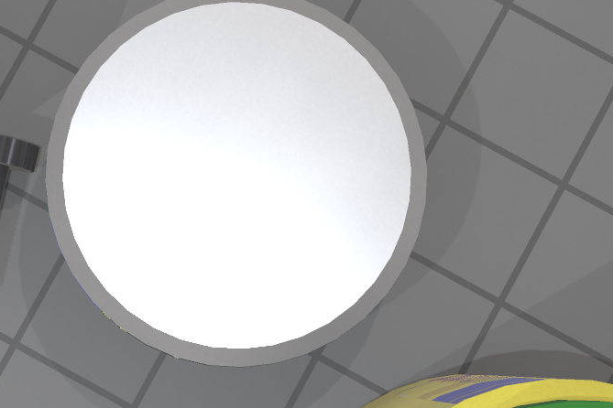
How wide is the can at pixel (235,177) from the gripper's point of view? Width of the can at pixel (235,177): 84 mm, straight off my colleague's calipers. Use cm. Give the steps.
Physical size = 8.4 cm, as given
There's nothing to calculate: the width is 8.4 cm.
